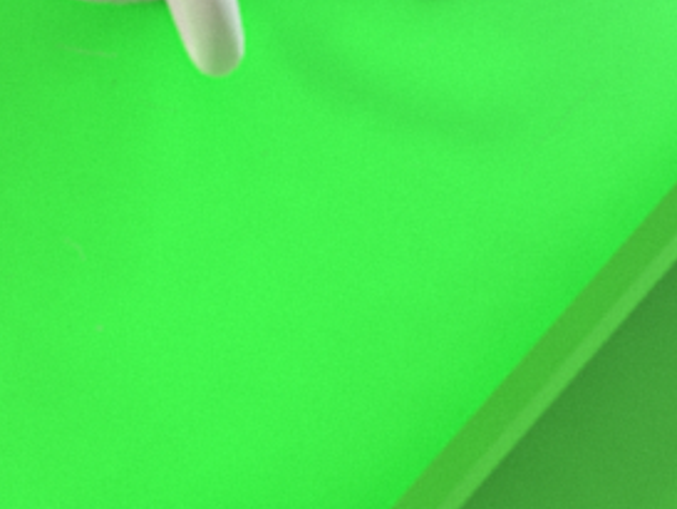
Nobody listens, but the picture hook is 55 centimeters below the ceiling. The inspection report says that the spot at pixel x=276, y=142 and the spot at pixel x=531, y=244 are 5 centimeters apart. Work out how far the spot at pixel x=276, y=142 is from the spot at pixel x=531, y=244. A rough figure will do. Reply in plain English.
From what you told me, 5 centimeters.
